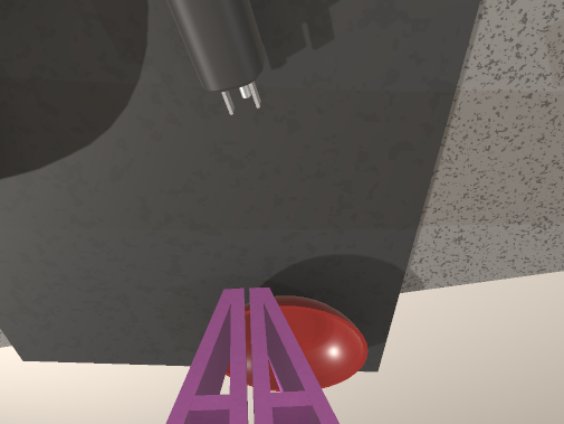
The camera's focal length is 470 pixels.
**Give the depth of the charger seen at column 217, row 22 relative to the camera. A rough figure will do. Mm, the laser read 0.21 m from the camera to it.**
0.21 m

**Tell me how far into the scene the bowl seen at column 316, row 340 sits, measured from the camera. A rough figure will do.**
0.45 m

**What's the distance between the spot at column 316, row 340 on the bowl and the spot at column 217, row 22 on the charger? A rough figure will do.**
0.32 m

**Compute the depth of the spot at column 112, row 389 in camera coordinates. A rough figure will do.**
2.29 m

